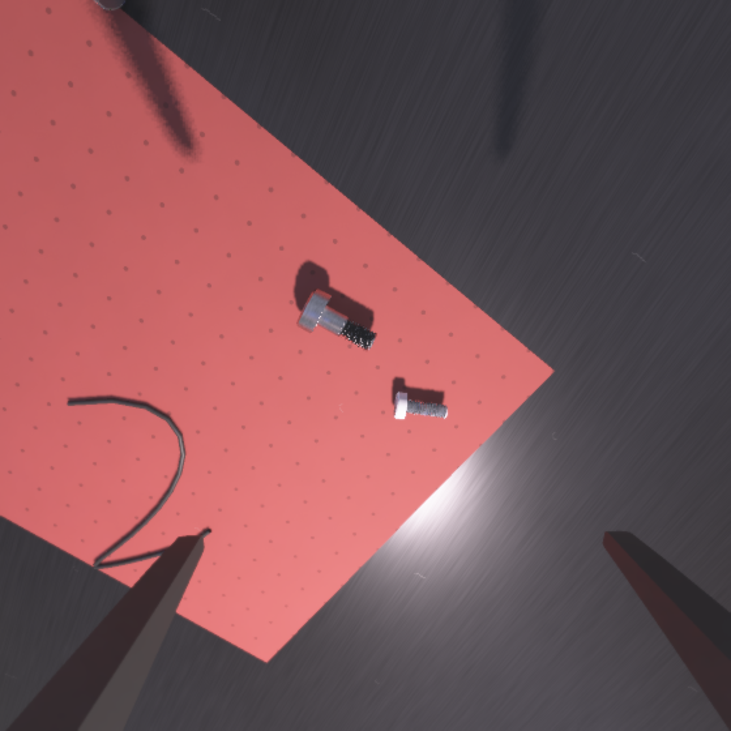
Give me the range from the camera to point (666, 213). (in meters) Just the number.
0.197
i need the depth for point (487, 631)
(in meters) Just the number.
0.285
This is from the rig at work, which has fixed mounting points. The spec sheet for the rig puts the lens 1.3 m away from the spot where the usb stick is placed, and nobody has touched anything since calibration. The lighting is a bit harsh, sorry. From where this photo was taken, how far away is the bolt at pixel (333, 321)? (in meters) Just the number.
0.2
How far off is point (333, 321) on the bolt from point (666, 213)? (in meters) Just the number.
0.179
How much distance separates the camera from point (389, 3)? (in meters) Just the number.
0.174
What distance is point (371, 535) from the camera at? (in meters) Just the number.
0.261
